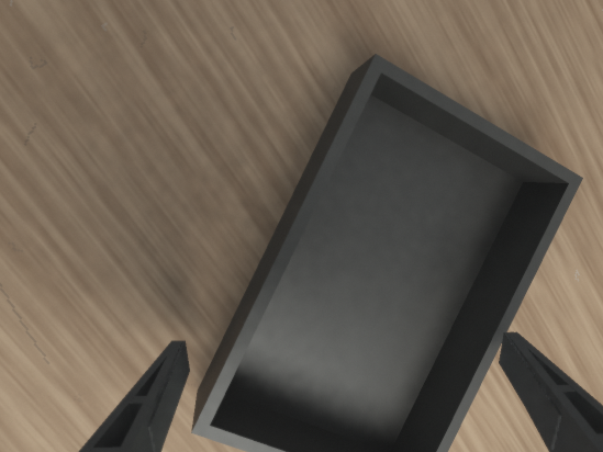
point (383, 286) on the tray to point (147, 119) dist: 0.11 m
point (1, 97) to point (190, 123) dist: 0.06 m
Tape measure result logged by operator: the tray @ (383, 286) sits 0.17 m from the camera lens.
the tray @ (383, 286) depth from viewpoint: 0.17 m
